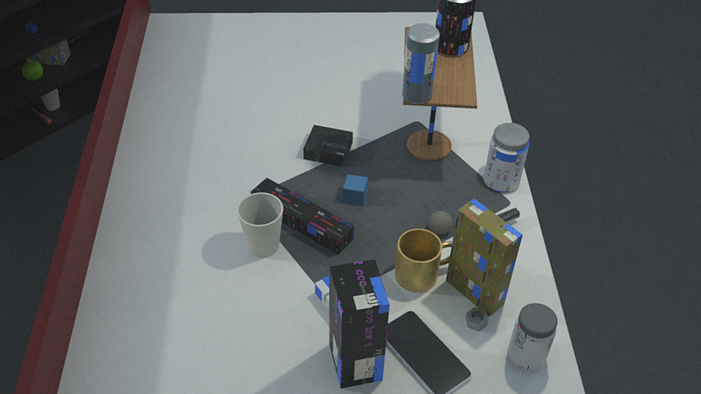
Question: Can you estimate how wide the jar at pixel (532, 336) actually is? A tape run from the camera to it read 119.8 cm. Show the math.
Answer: Distance from the camera = 119.8 cm (as stated)
Edge pixels: (513, 329), (552, 342)
Size in pixels = sqrt((552 - 513)^2 + (342 - 329)^2) = 41 px
Focal length: about 800 px
Real size = distance from the camera * size in pixels / focal length = 119.8 * 41 / 800 = 6.1 cm
